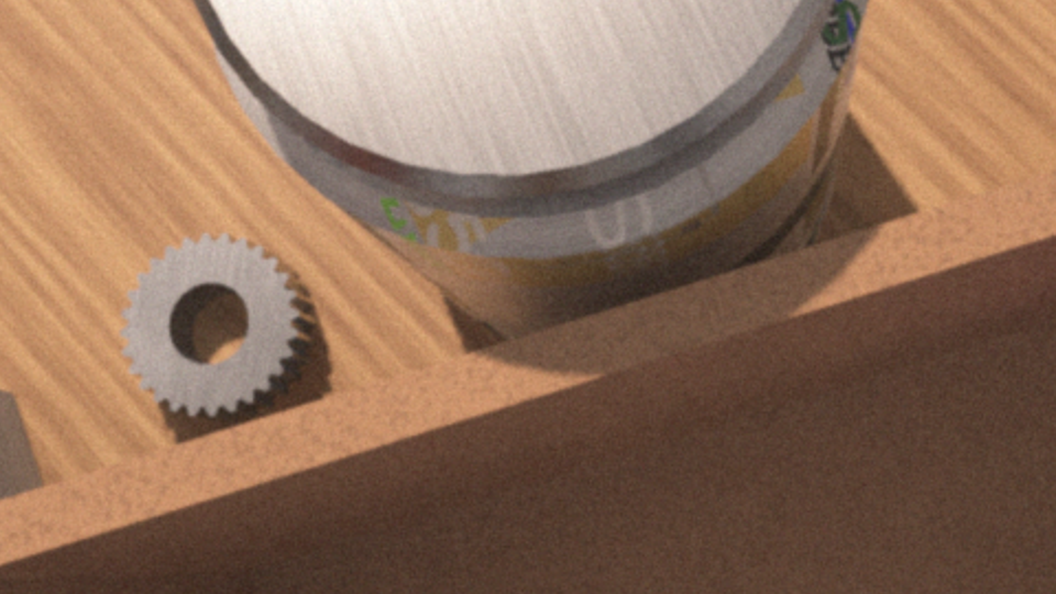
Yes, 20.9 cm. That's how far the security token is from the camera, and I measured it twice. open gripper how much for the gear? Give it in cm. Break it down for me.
Distance ≈ 30.7 cm
Opposite edges: (142, 285), (300, 376)
Size in pixels = √((300 − 142)² + (376 − 285)²) = 182 px
Focal length ≈ 1660 px
Real size = distance × size in pixels ÷ focal length = 30.7 × 182 ÷ 1660 = 3.4 cm
